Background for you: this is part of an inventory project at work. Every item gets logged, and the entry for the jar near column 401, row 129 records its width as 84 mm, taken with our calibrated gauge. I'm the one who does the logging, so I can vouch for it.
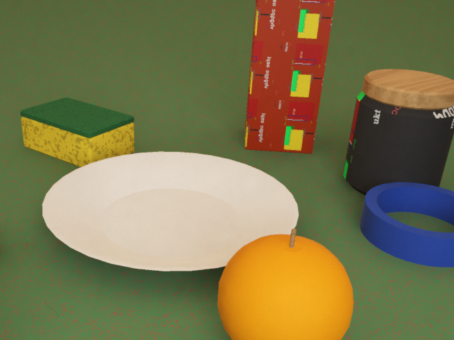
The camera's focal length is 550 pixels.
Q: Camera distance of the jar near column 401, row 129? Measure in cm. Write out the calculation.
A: True span ~ 8.4 cm (given)
Edges: (351, 125), (451, 143)
Apparent span = sqrt((451 - 351)**2 + (143 - 125)**2) = 102 px
Depth = focal length * true span / apparent span = 550 * 8.4 / 102 = 45.3 cm
